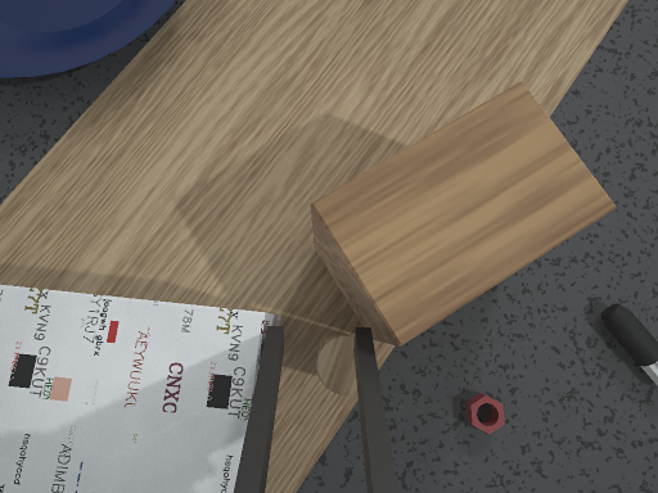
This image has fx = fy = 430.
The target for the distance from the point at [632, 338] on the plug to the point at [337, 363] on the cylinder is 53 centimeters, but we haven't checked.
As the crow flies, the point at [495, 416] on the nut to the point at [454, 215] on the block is 12.3 centimeters.
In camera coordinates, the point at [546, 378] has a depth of 22.3 centimeters.
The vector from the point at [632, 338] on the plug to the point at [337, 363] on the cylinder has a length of 15.4 centimeters.
